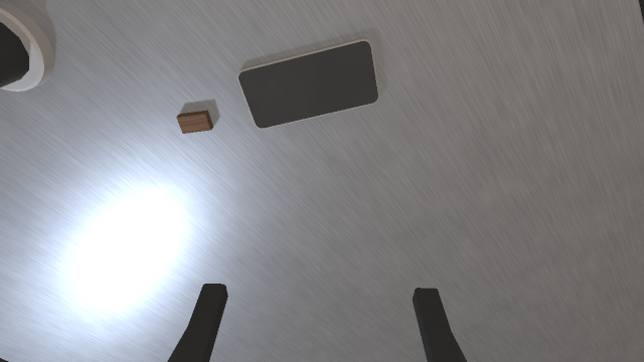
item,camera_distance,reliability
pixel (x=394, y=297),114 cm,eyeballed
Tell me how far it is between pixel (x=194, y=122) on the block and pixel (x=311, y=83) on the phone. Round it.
Around 15 cm.
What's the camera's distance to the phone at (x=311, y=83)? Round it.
Around 38 cm.
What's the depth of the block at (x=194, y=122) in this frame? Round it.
Around 40 cm.
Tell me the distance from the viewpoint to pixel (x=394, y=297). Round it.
Around 60 cm.
